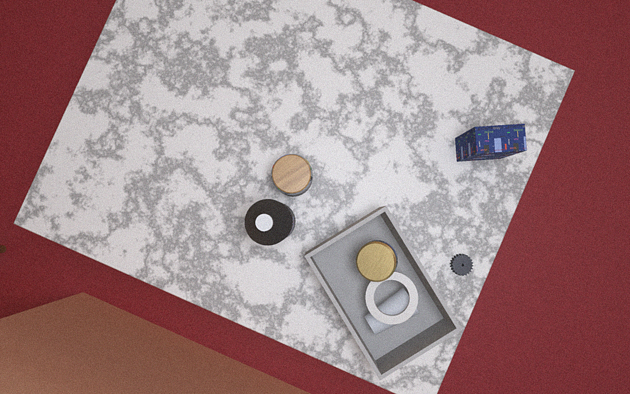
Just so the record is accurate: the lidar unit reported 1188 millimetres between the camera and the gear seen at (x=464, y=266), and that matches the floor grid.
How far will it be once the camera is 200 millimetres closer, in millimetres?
988 millimetres.
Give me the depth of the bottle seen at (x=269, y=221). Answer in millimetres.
918 millimetres.
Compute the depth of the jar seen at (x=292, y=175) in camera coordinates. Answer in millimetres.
1116 millimetres.
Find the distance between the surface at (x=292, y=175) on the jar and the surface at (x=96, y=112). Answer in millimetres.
465 millimetres.
